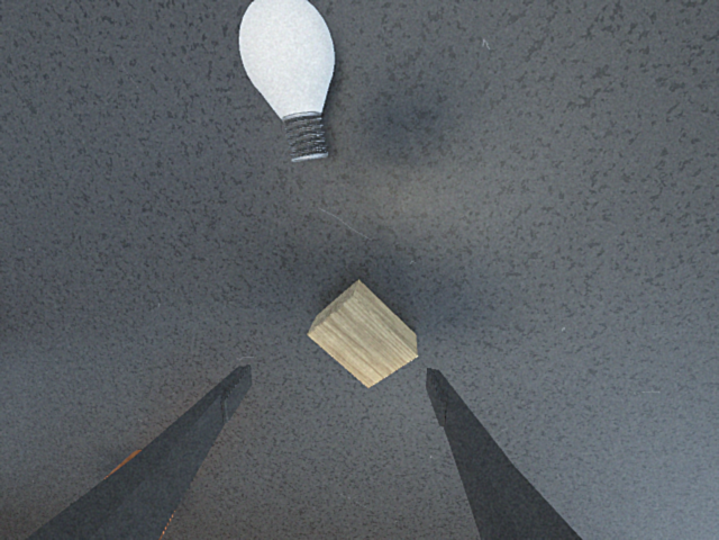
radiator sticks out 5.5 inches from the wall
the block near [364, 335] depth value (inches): 6
